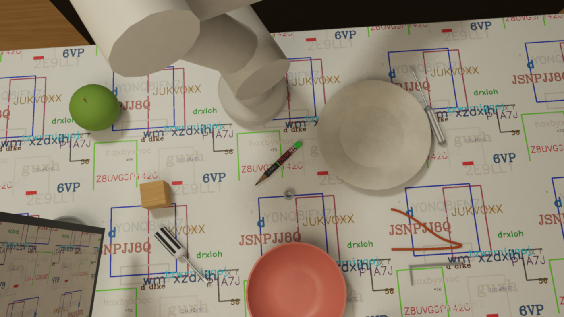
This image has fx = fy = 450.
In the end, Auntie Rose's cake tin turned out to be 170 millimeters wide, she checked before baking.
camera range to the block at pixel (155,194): 712 millimeters
